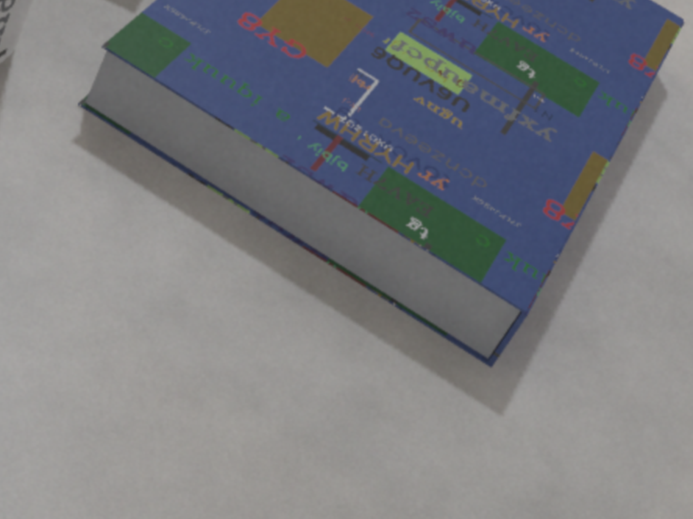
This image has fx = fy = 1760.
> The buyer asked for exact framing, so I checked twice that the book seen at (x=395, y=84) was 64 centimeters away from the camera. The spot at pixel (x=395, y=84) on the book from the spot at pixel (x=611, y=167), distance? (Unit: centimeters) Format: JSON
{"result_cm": 11.7}
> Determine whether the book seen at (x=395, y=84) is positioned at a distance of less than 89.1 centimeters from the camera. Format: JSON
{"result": true}
